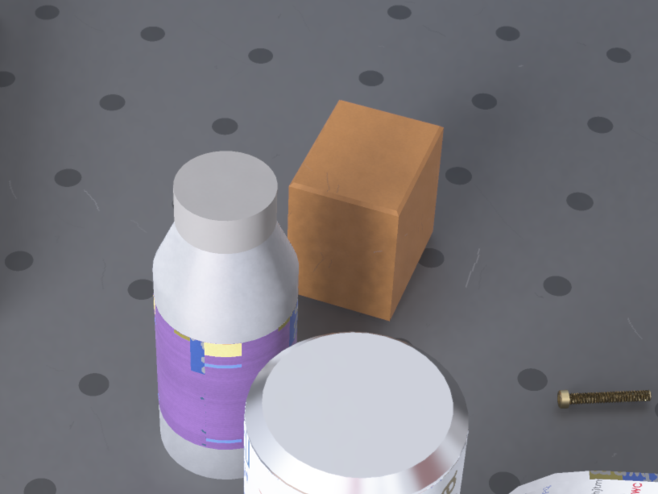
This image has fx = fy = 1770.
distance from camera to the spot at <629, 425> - 23.2 inches
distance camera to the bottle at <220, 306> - 20.3 inches
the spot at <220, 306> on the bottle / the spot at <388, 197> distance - 3.8 inches
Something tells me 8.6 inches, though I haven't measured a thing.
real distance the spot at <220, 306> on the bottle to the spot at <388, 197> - 3.8 inches
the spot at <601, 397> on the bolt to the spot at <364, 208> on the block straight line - 4 inches
